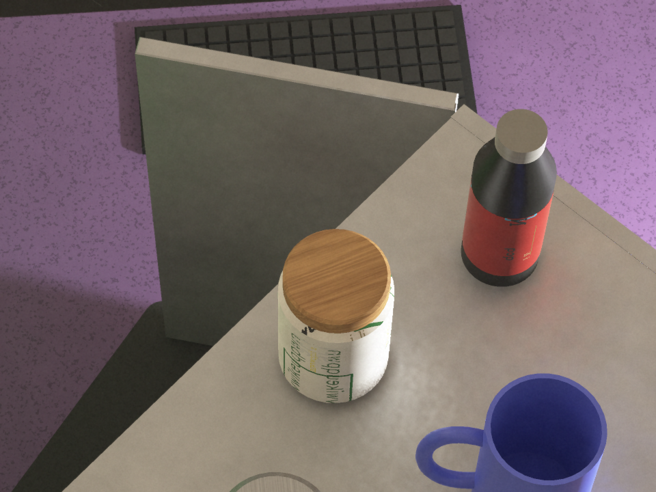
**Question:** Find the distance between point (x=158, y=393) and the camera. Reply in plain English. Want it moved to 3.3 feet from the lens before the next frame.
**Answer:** Its depth is about 6.1 feet.

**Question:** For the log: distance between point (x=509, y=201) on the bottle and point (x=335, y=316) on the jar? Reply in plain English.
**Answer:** Roughly 0.4 feet.

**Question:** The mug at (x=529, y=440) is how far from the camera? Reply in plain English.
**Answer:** Roughly 4.4 feet from the viewpoint.

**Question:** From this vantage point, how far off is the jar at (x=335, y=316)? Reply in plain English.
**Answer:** Roughly 4.2 feet from the viewpoint.

